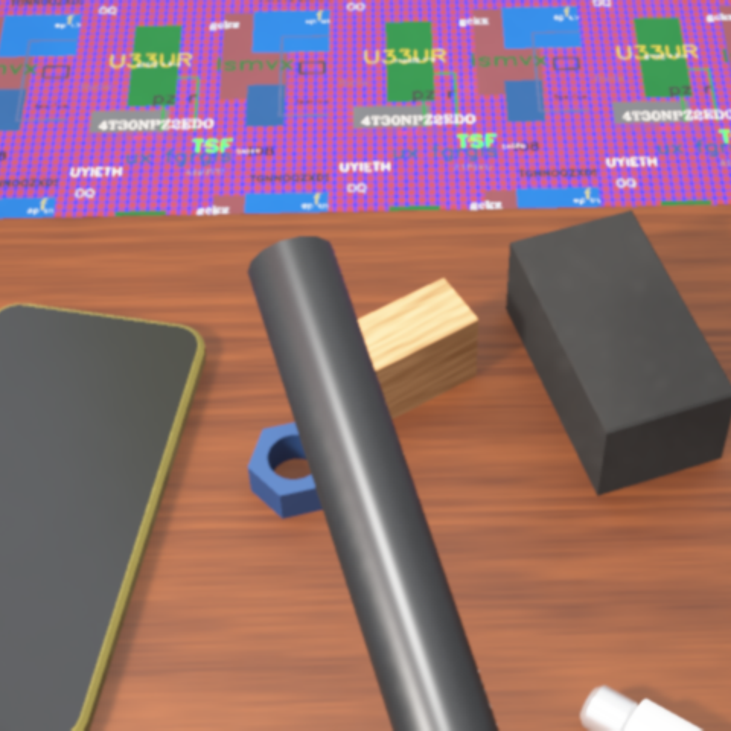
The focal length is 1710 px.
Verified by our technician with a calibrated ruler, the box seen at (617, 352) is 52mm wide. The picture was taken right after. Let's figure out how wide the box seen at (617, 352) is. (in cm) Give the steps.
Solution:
Actual size ≈ 5.2 cm (given)
No estimate is needed, so the answer is 5.2 cm.
